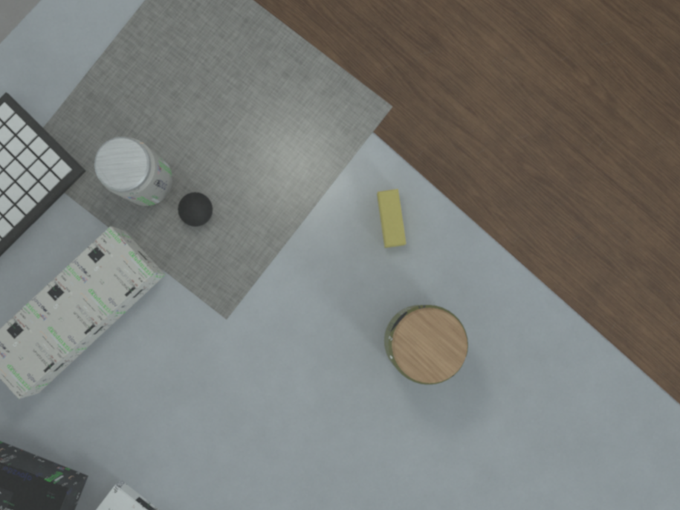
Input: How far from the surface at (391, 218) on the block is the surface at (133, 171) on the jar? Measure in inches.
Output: 11.5 inches
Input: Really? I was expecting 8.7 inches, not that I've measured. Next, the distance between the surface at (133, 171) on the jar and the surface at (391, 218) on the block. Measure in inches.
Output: 11.5 inches
